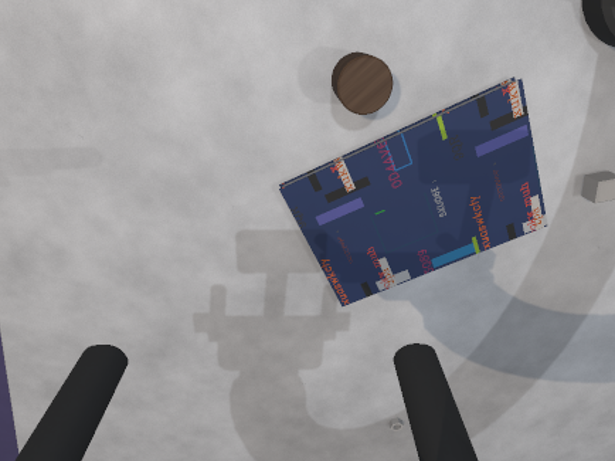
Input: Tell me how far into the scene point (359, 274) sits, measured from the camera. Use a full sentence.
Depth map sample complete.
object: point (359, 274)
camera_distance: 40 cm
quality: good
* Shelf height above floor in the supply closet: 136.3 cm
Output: The distance from the camera to point (359, 274) is 40 cm.
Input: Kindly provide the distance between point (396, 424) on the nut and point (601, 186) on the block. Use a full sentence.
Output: The straight-line distance between point (396, 424) on the nut and point (601, 186) on the block is 38.2 cm.
